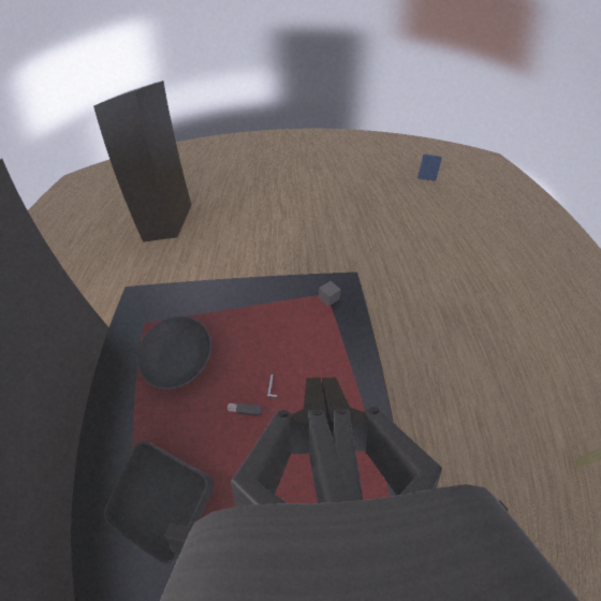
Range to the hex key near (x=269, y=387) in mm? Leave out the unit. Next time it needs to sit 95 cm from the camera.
430
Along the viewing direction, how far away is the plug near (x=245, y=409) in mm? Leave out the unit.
398
